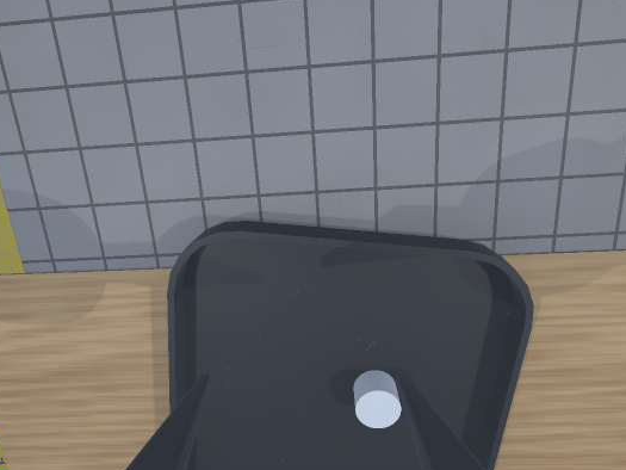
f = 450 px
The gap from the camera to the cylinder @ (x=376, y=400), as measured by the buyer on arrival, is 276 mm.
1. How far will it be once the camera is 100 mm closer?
176 mm.
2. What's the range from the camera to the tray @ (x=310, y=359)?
294 mm.
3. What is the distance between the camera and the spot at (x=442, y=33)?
241 mm.
